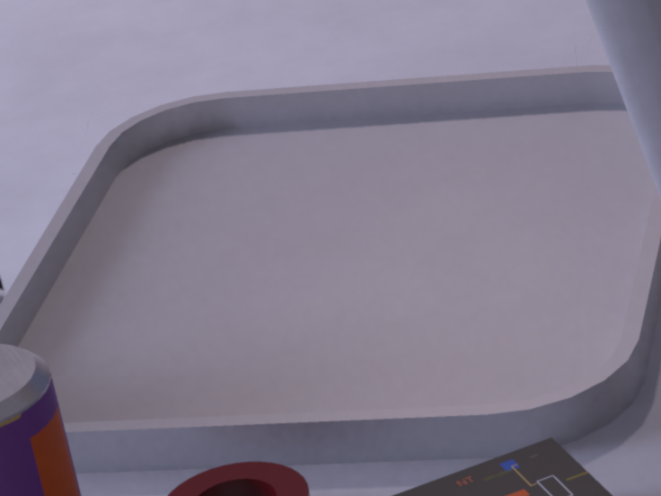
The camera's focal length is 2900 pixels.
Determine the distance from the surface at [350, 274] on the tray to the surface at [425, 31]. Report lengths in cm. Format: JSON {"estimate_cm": 26}
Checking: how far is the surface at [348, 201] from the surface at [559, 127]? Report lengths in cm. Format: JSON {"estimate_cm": 11}
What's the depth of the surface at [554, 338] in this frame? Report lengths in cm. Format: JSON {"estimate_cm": 116}
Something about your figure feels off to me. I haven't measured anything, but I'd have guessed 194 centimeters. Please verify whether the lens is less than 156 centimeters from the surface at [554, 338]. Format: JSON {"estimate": true}
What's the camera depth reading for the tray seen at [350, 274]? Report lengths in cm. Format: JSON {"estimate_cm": 124}
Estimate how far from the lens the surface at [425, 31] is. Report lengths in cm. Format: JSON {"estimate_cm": 147}
